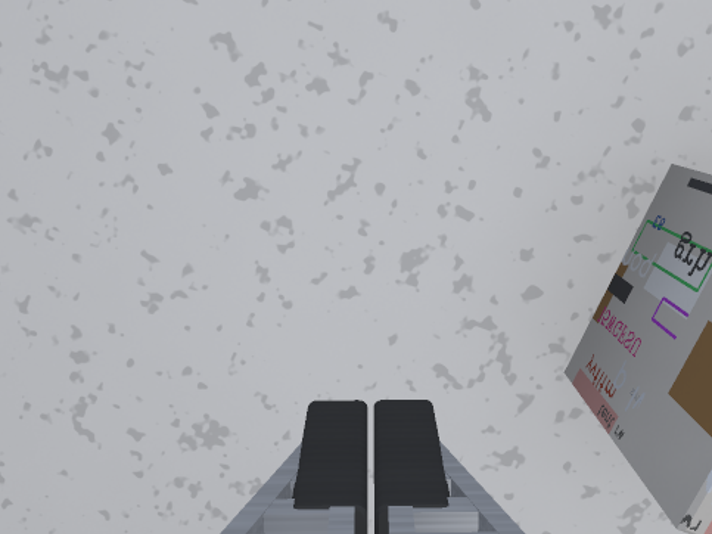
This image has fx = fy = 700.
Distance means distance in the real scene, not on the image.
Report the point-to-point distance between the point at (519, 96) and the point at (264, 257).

The distance is about 6.8 cm.

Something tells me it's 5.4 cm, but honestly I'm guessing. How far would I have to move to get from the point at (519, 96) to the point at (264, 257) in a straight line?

6.8 cm

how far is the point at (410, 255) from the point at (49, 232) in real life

Approximately 8.2 cm.

